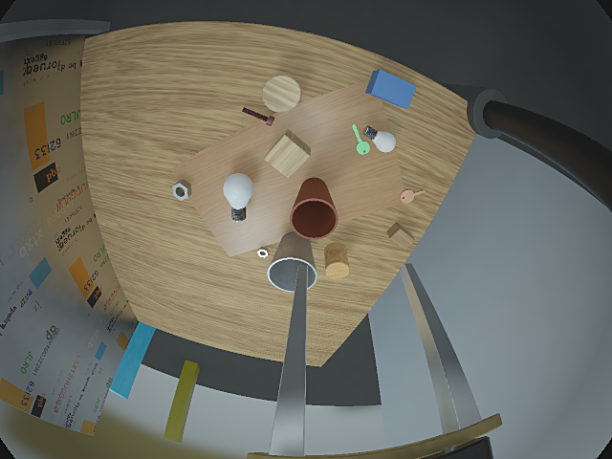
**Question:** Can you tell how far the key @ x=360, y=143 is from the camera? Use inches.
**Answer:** ~13.1 in

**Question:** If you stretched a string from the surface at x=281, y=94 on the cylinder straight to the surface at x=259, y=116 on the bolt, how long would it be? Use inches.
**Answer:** ~2.3 in

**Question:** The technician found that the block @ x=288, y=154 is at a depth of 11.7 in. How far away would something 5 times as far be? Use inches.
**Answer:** 58.5 in

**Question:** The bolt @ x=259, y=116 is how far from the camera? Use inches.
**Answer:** ~11.7 in

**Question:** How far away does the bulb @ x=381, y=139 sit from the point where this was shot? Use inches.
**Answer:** ~11.7 in

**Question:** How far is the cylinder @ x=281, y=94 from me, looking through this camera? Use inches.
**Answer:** ~10 in

